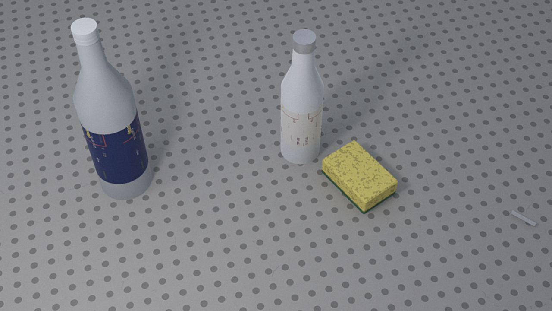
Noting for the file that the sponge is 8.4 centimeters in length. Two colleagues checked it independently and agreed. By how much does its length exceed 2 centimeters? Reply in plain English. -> That would be 6.4 centimeters.
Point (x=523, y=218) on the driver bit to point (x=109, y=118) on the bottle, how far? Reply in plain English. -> Taking depth into account, point (x=523, y=218) on the driver bit and point (x=109, y=118) on the bottle are 48.6 centimeters apart.
